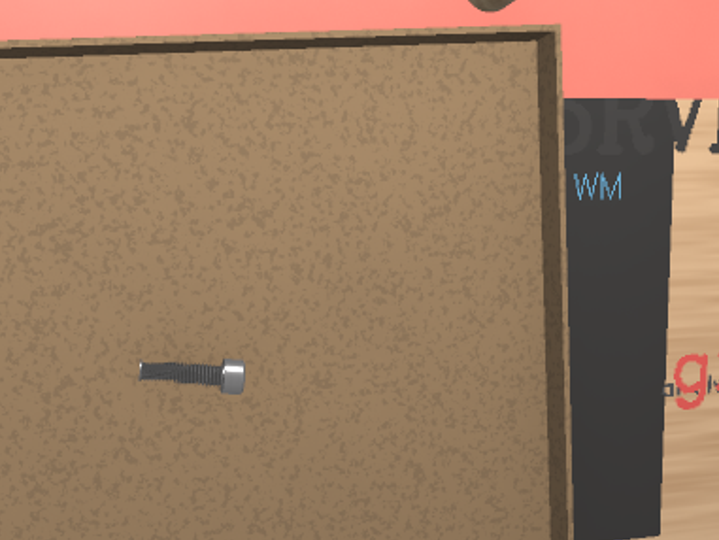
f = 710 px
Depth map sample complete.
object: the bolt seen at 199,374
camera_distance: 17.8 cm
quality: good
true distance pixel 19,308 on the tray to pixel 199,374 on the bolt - 4.8 cm.
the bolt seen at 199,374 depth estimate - 17.8 cm.
